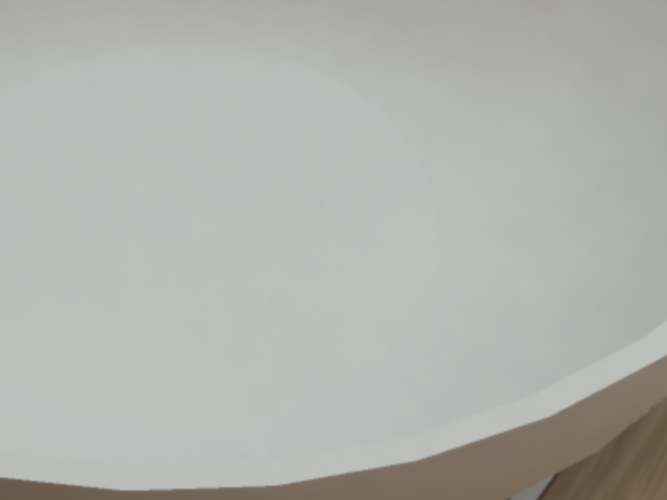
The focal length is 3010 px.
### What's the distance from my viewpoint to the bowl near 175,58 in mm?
The bowl near 175,58 sits 397 mm from the camera.

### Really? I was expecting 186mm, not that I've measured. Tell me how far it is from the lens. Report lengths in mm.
The range from the camera to the bowl near 175,58 is 397 mm.

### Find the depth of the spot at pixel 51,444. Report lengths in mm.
Along the camera's viewing axis, the spot at pixel 51,444 is 353 mm out.

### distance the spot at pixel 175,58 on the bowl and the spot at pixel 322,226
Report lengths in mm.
The Euclidean distance from the spot at pixel 175,58 on the bowl to the spot at pixel 322,226 measures 35 mm.

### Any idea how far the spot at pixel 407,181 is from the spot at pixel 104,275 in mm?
A straight line from the spot at pixel 407,181 to the spot at pixel 104,275 would be 41 mm long.

